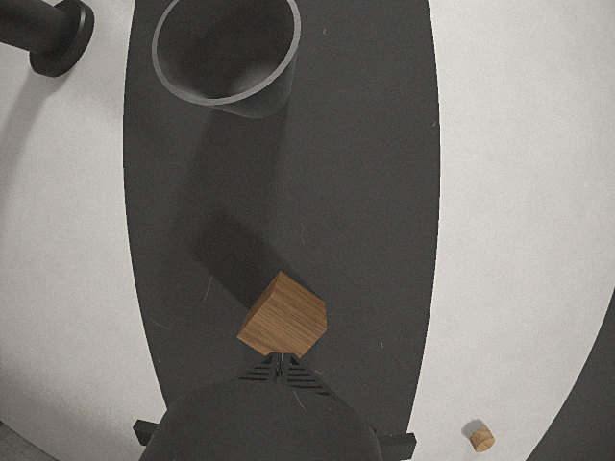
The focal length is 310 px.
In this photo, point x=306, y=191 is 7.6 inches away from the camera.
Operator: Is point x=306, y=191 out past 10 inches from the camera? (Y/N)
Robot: N
